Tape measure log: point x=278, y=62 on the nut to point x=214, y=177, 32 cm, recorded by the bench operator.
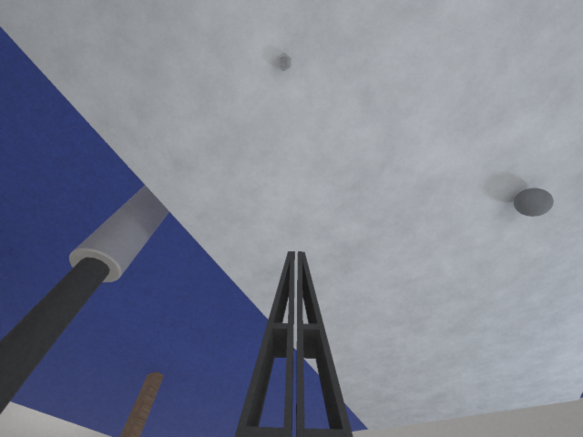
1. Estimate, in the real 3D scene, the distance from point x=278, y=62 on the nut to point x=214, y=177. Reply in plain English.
You said it's 32 cm.
